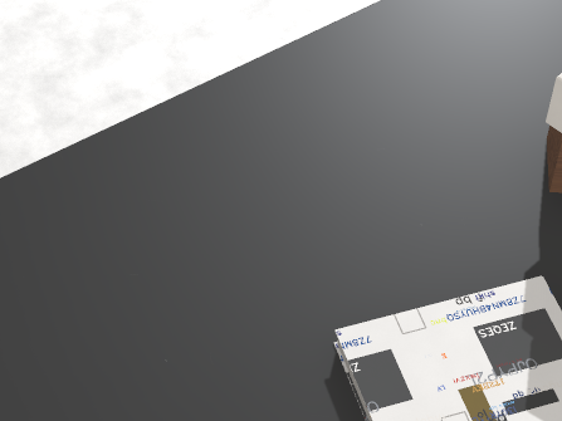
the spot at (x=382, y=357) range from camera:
80.1 cm
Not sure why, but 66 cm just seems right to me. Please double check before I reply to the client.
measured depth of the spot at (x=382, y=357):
80.1 cm
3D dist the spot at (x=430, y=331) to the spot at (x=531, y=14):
28 cm
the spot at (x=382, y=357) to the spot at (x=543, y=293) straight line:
10.3 cm
